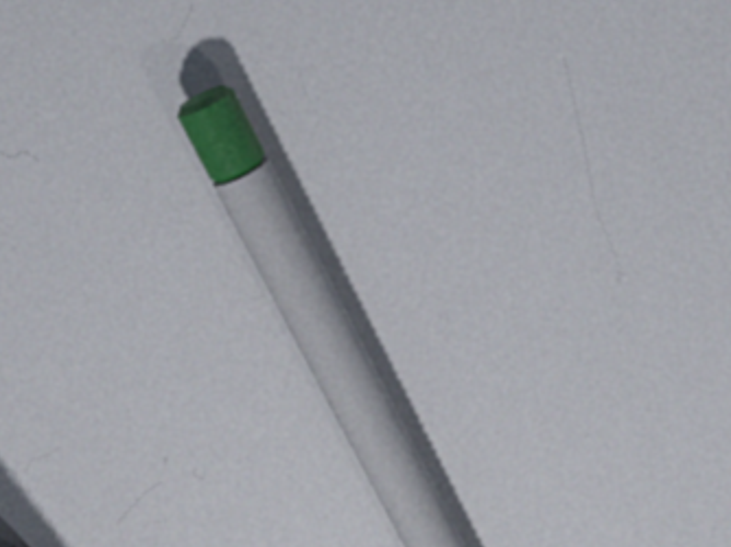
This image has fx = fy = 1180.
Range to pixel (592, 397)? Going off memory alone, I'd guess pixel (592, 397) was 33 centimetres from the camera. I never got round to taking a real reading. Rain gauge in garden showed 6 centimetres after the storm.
18.9 centimetres.

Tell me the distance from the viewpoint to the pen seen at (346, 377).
17.8 centimetres.

